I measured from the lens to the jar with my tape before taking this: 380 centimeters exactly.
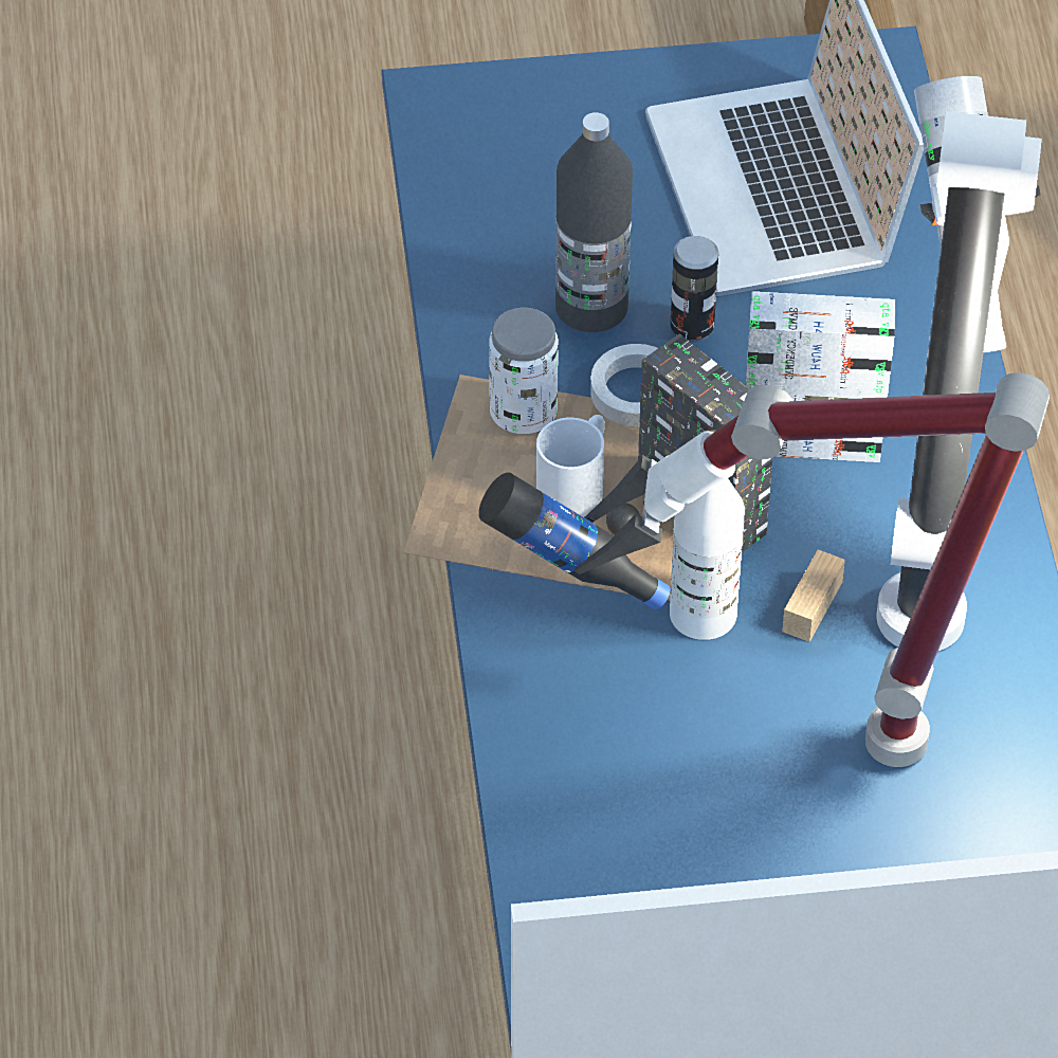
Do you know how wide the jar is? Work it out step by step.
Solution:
Distance from the camera ~ 380.0 cm (from the question)
Opposite edges: (490, 370), (557, 370)
Size in pixels = 557 - 490 = 67 px
Focal length ~ 3830 px
Real size = distance from the camera * size in pixels / focal length = 380.0 * 67 / 3830 = 6.6 cm
